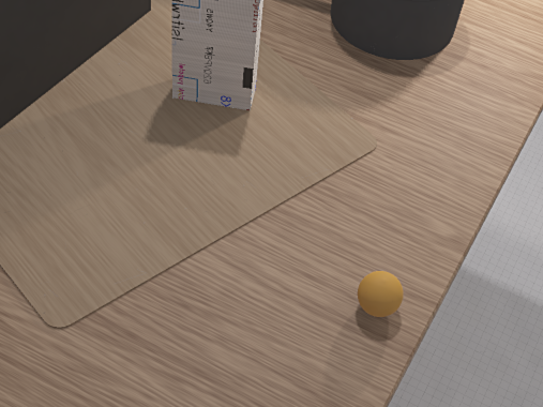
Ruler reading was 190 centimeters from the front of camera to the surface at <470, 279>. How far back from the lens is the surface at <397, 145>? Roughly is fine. 103 centimeters.
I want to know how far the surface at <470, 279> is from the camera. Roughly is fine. 190 centimeters.
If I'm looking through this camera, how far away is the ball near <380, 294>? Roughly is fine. 85 centimeters.
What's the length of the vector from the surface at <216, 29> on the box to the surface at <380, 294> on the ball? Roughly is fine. 33 centimeters.
